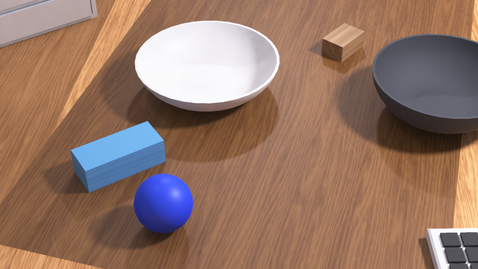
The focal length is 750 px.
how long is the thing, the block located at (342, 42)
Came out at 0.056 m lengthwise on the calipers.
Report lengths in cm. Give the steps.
Actual size ~ 5.6 cm (from the question)
No estimate is needed, so the answer is 5.6 cm.
